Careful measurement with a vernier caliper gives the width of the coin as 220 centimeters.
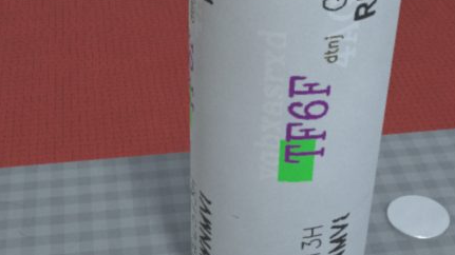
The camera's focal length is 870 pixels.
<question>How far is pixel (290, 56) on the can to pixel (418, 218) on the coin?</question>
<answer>My estimate is 11 centimeters.</answer>
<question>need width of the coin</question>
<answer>220 centimeters can't be right. It looks like about 2 centimeters.</answer>
